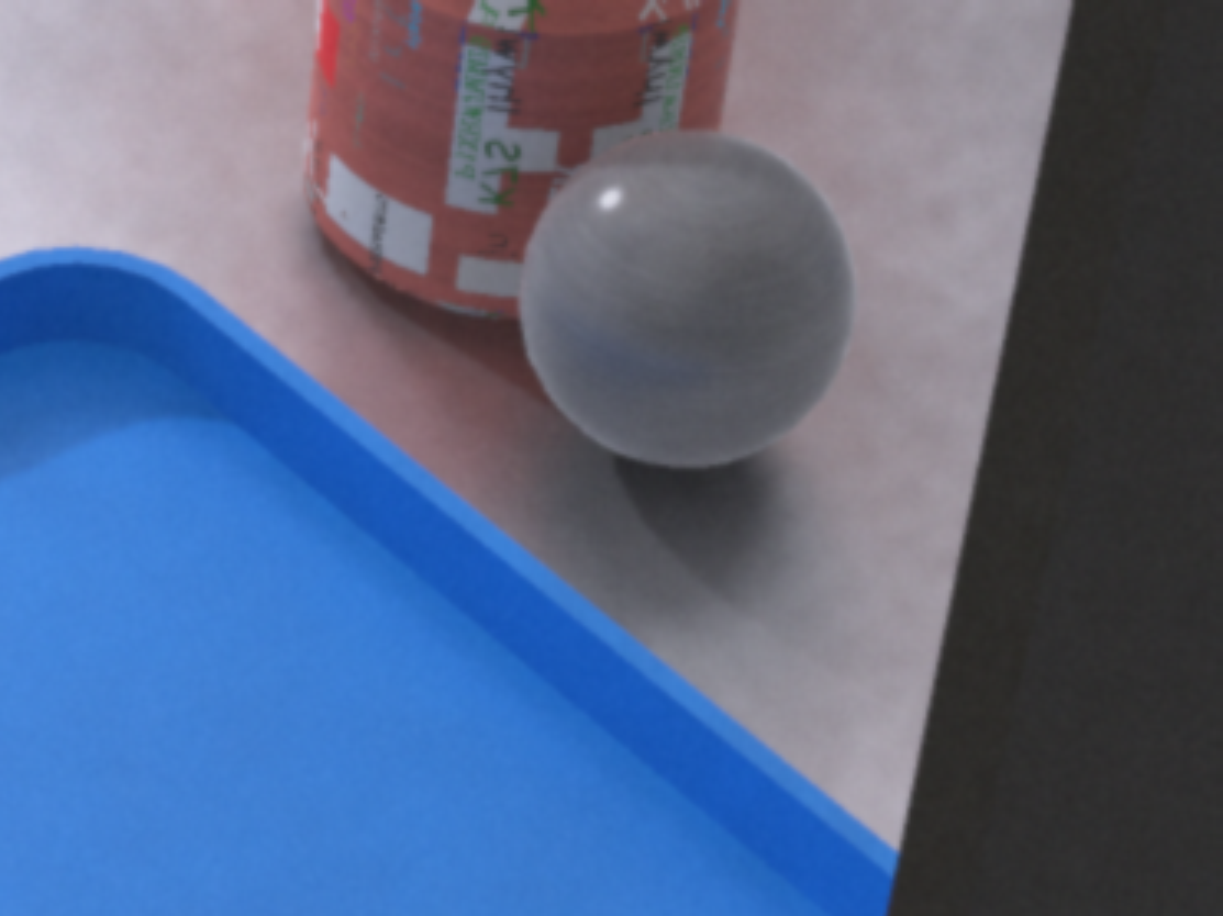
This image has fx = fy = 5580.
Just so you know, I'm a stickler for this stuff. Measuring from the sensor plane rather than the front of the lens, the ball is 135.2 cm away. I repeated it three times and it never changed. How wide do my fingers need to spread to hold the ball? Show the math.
Depth ≈ 135.2 cm (given)
Endpoints: (568, 416), (806, 179)
Apparent size = √((806 − 568)² + (416 − 179)²) = 336 px
Actual size = depth × apparent size / focal length = 135.2 × 336 / 5580 = 8.1 cm
